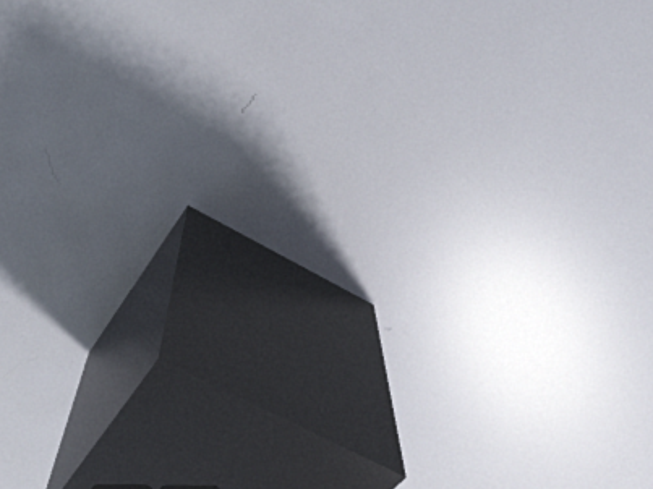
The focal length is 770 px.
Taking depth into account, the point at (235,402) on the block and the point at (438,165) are 2.8 inches apart.
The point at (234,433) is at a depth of 5.6 inches.
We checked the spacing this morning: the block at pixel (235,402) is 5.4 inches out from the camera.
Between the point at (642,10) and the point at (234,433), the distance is 4.5 inches.
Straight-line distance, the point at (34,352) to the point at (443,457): 4.6 inches.
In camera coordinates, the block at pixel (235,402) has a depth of 5.4 inches.
